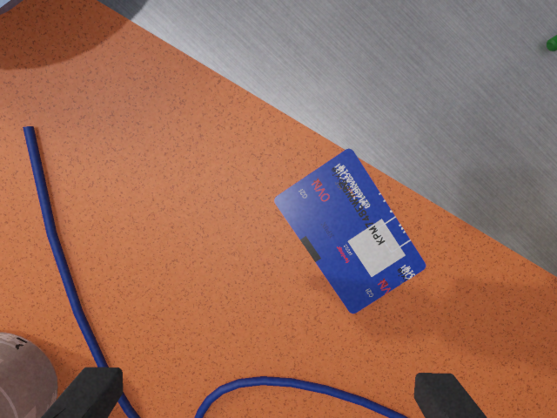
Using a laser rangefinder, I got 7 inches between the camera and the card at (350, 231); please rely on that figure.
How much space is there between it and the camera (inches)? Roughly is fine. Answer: 7 inches
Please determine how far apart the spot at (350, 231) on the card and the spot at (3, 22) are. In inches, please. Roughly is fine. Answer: ~7 inches
